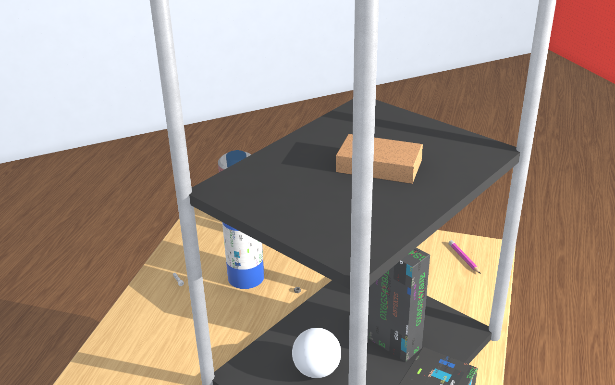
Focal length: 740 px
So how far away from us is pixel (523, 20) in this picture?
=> 404.3 cm
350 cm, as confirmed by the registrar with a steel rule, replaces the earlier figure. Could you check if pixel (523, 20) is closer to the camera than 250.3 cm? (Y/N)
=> N
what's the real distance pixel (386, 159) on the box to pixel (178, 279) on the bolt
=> 42.7 cm
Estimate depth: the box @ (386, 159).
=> 74.1 cm
